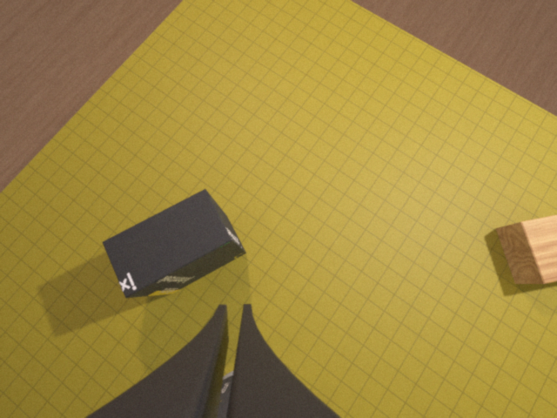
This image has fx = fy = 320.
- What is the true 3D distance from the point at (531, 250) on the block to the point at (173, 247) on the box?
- 26 cm.
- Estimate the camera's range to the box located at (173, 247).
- 19 cm.
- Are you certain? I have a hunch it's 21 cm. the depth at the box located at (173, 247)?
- 19 cm.
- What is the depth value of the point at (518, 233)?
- 25 cm.
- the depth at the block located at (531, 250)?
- 24 cm.
